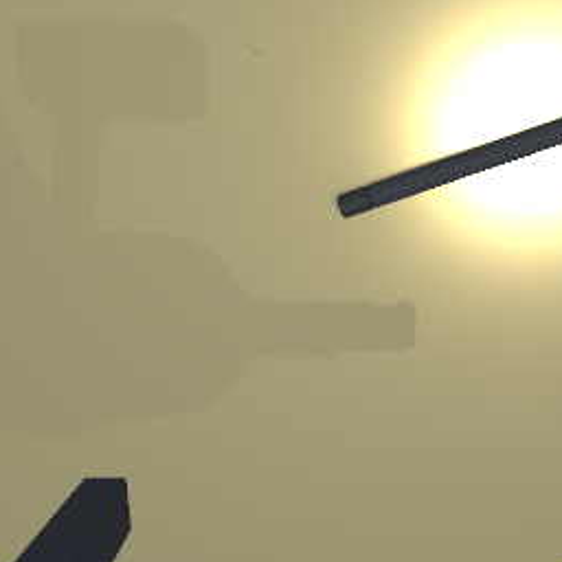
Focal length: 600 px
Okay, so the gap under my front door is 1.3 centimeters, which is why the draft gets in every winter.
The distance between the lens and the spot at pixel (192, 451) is 27 centimeters.
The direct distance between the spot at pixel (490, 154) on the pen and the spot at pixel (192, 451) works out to 18 centimeters.
